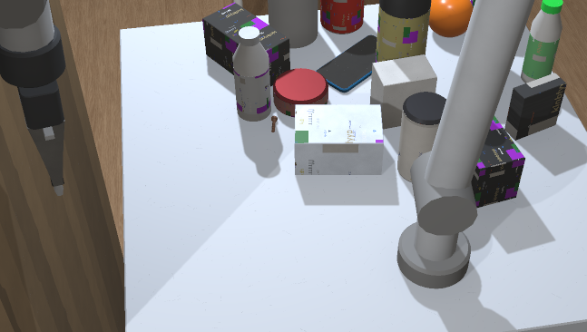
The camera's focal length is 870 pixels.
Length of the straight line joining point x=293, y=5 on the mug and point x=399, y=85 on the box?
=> 249 millimeters
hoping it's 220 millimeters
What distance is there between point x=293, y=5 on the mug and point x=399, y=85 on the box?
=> 249 millimeters
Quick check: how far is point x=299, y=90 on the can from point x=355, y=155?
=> 166 millimeters
